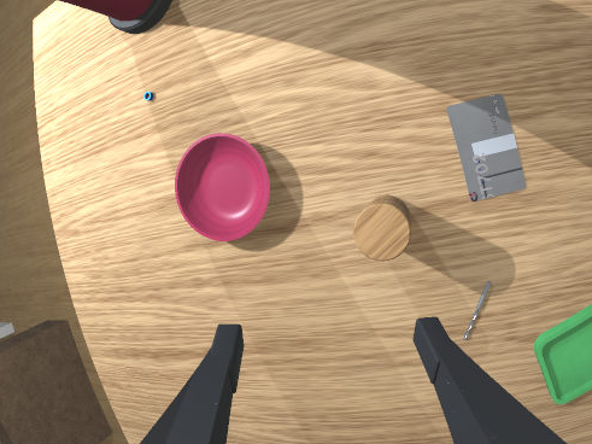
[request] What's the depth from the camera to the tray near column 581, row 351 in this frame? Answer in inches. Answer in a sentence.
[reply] The scene depth at the tray near column 581, row 351 is 11.1 inches.
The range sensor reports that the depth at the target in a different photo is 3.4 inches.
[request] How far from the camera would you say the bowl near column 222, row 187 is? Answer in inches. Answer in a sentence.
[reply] Relative to the camera, the bowl near column 222, row 187 sits at a depth of 14.3 inches.
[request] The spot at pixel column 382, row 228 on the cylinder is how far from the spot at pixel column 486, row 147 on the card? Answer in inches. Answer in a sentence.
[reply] Going straight from the spot at pixel column 486, row 147 on the card to the spot at pixel column 382, row 228 on the cylinder covers 5.1 inches.
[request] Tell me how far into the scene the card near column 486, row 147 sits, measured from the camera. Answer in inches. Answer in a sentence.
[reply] The depth of the card near column 486, row 147 is 11.4 inches.
